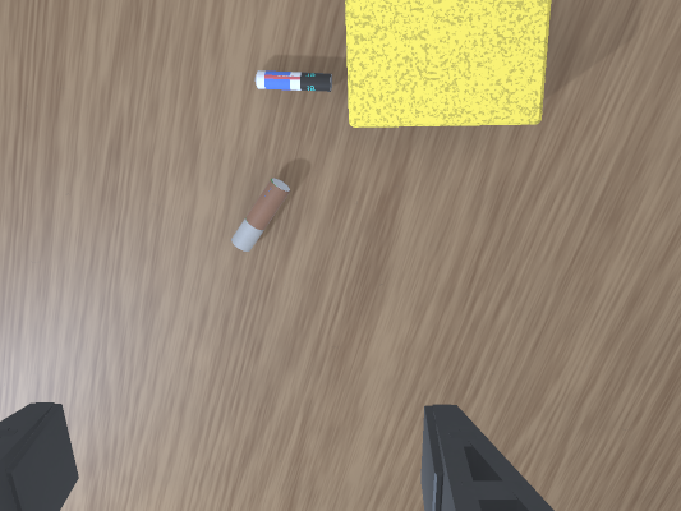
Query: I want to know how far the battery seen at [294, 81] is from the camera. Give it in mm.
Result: 354 mm.
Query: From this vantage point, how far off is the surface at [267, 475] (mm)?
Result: 478 mm.
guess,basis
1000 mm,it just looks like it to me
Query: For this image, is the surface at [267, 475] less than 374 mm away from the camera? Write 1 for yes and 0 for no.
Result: 0
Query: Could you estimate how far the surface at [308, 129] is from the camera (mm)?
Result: 375 mm.
